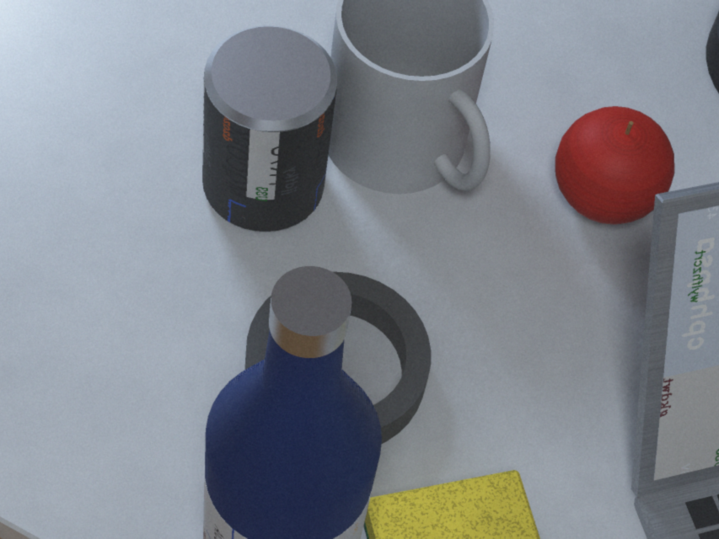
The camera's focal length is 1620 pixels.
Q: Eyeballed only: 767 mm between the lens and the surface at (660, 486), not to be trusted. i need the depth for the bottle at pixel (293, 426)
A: 646 mm
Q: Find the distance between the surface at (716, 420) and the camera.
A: 871 mm
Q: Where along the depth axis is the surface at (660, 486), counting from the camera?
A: 887 mm
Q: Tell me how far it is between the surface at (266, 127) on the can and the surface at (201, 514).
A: 212 mm
